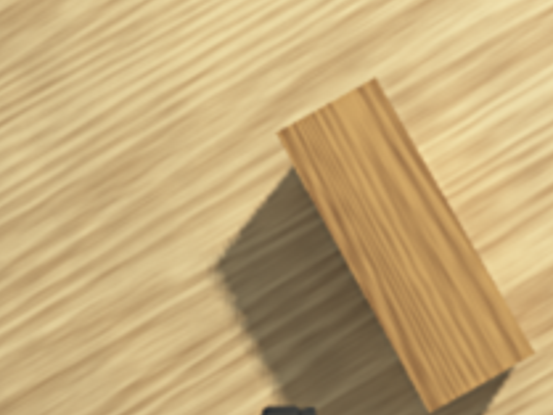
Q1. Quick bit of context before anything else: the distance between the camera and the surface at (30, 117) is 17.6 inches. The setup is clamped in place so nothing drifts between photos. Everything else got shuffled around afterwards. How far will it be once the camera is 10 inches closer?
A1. 7.6 inches

